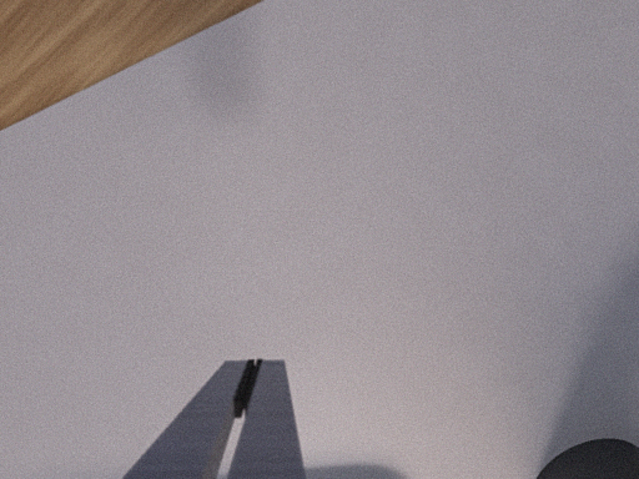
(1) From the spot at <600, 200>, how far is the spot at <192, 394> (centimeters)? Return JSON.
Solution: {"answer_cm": 19.1}
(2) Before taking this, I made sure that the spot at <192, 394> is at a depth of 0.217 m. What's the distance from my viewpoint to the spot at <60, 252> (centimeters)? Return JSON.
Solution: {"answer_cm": 18.5}
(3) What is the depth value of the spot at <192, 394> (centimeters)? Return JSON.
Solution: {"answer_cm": 21.7}
